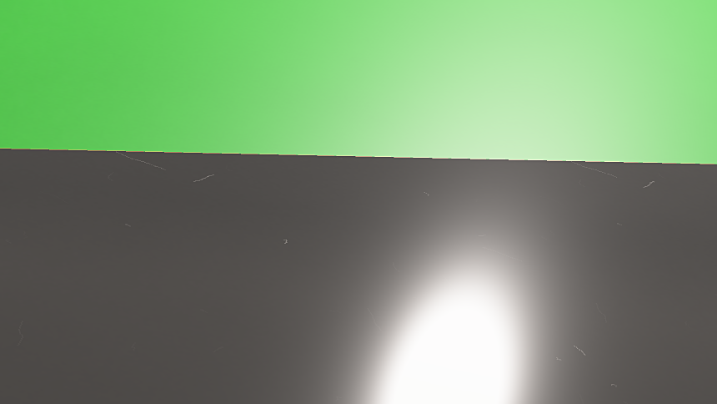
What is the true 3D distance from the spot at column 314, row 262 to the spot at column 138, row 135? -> 5.2 cm
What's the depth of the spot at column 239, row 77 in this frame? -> 24 cm
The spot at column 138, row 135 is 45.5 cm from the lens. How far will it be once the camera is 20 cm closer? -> 25.5 cm
